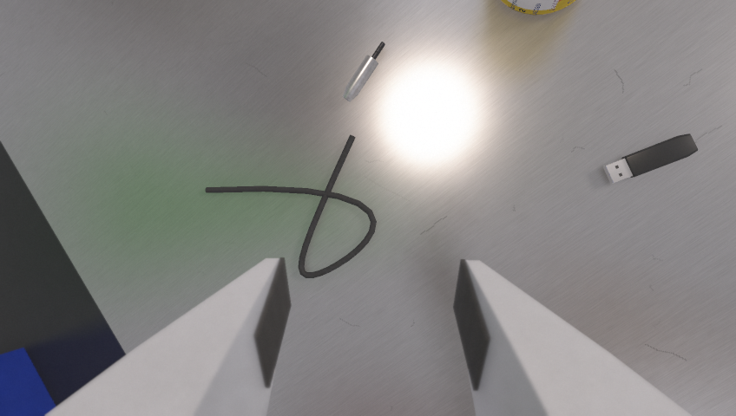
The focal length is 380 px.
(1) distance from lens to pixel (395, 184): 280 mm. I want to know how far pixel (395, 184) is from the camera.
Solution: 280 mm
